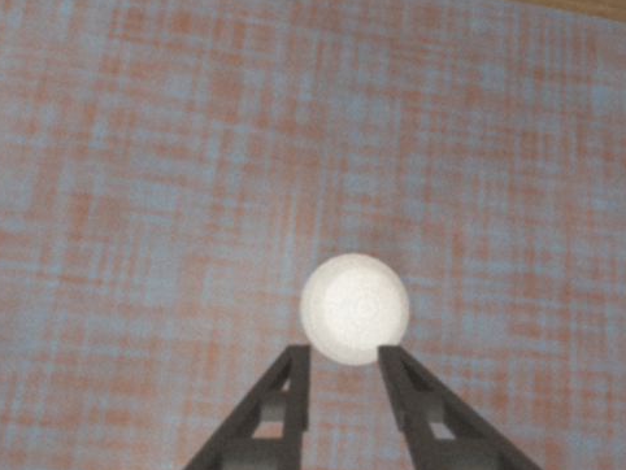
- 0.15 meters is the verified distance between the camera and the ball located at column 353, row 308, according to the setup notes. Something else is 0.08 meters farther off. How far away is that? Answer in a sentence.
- It works out to 0.23 meters.
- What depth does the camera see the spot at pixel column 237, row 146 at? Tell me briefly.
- 0.193 meters.
